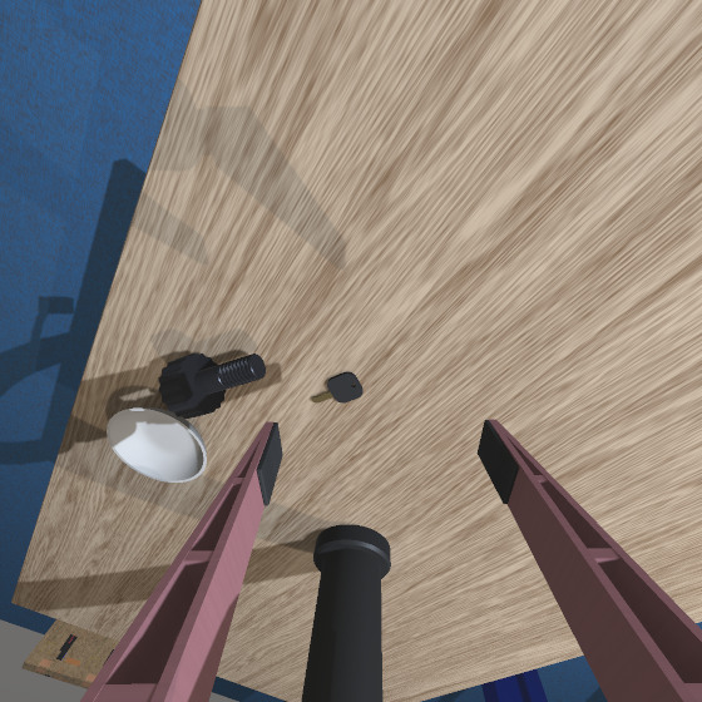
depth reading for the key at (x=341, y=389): 0.242 m
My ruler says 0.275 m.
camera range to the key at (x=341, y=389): 0.275 m
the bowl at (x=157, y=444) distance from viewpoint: 0.33 m
